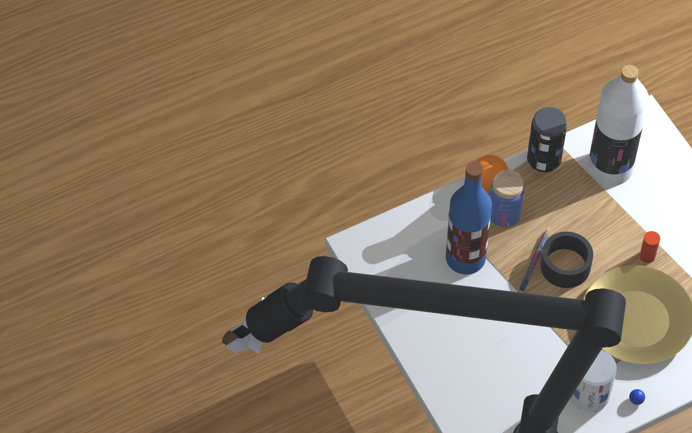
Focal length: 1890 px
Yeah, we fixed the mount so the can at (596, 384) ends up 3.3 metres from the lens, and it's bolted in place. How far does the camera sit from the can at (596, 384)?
3.3 metres

